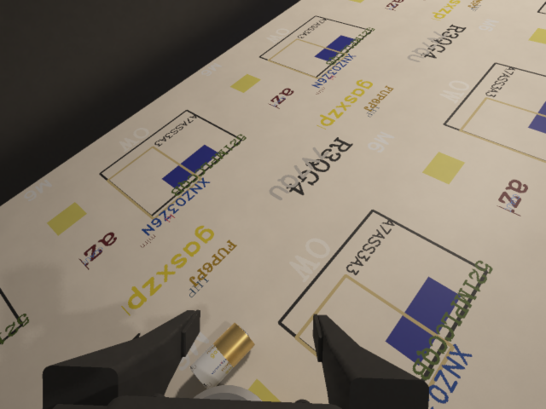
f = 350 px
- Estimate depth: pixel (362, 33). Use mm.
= 597
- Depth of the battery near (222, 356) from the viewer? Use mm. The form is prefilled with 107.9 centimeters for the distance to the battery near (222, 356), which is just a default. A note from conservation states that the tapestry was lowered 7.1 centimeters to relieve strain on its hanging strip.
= 285
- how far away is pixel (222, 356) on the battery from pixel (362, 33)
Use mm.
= 551
